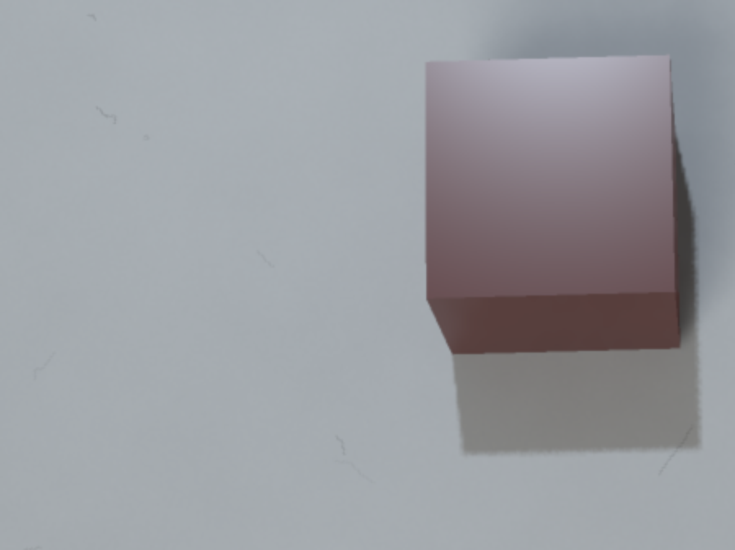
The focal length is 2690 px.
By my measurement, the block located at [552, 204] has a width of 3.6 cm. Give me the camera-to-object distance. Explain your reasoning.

True span ≈ 3.6 cm (given)
Edge pixels: (426, 207), (674, 202)
Apparent span = sqrt((674 - 426)^2 + (207 - 202)^2) = 248 px
Distance from the camera = focal length * true span / apparent span = 2690 * 3.6 / 248 = 39.0 cm
